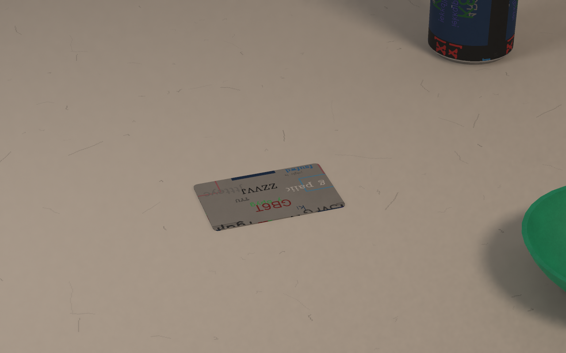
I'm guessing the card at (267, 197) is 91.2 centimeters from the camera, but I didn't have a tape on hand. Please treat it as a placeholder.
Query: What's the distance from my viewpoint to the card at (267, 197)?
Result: about 77.6 centimeters
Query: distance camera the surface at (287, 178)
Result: about 79.4 centimeters
